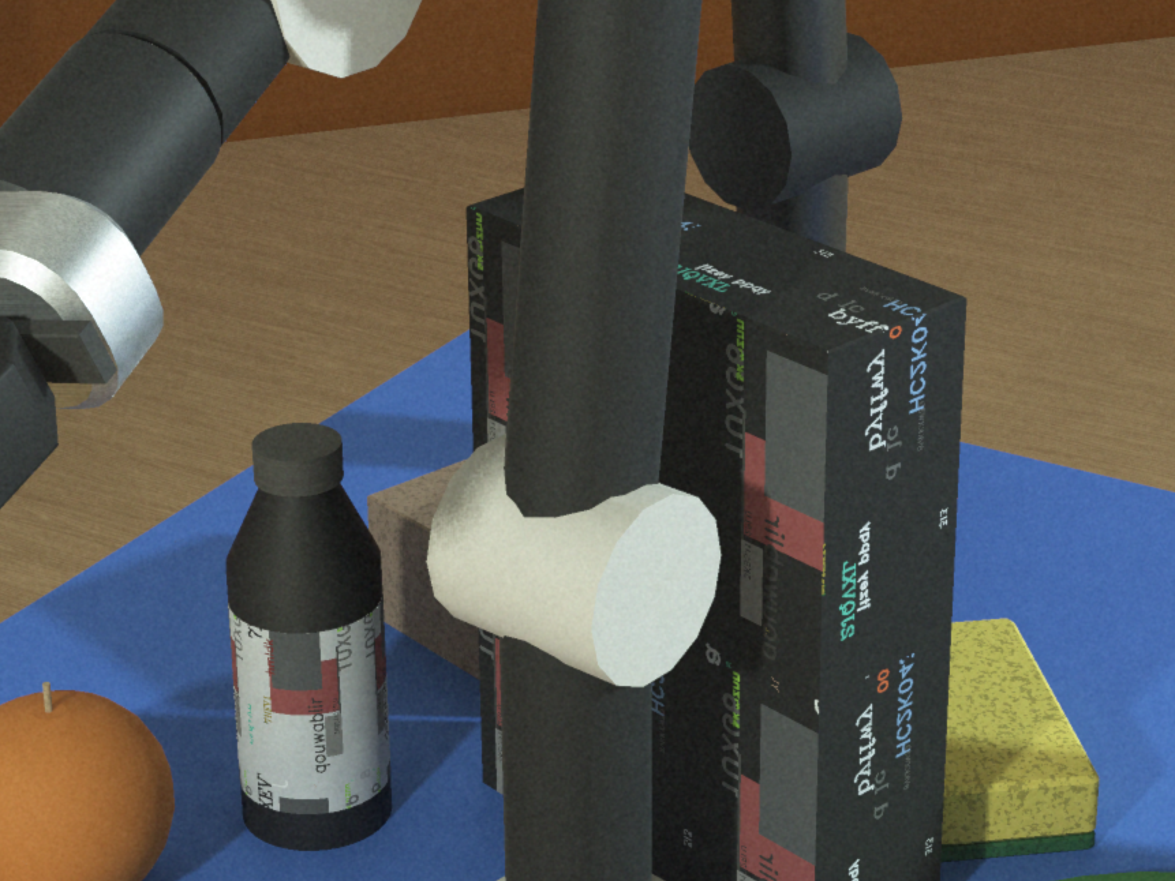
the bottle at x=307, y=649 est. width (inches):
2
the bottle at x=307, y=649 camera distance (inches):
38.3
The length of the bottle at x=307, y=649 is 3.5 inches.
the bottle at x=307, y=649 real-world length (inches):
3.5
